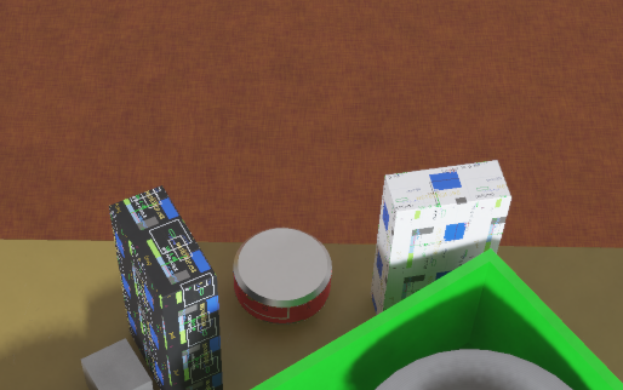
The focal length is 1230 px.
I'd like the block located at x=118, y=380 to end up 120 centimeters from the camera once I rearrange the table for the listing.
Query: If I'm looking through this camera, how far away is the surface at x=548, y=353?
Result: 94.3 centimeters
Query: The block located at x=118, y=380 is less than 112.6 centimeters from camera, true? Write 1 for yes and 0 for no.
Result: 1
